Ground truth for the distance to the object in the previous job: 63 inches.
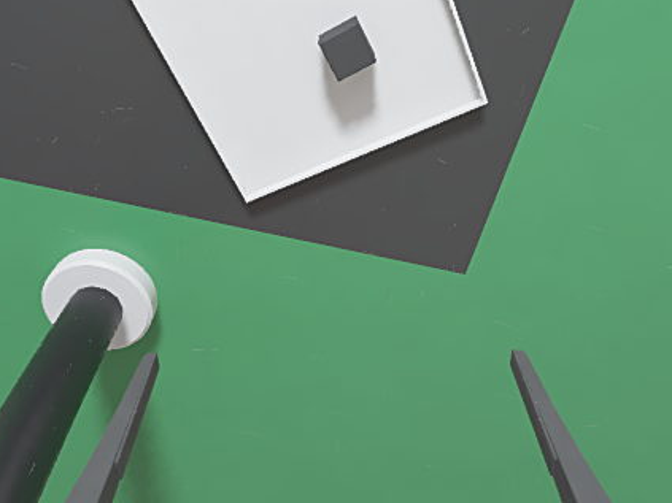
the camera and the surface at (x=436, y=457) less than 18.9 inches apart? no
